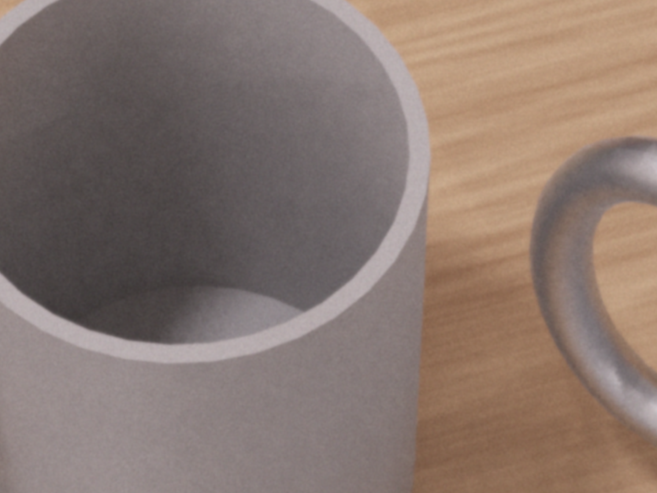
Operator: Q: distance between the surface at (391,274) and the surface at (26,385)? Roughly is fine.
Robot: 6 centimetres
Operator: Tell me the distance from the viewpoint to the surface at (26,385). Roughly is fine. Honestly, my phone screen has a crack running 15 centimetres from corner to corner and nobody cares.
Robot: 55 centimetres
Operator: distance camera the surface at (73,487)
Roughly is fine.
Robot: 57 centimetres
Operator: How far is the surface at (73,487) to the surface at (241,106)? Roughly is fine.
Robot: 7 centimetres
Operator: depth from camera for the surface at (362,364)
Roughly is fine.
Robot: 56 centimetres
